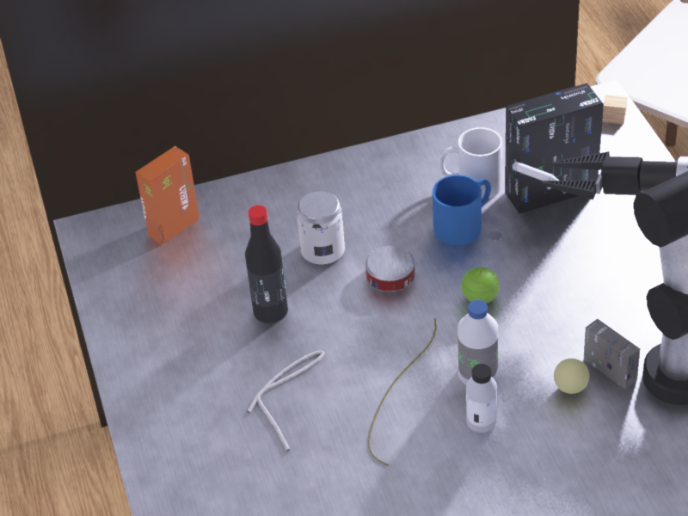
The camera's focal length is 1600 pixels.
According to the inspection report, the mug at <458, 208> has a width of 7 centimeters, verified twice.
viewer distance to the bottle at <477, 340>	210 centimeters.
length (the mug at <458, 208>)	10 centimeters.
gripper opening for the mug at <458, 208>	7 centimeters.
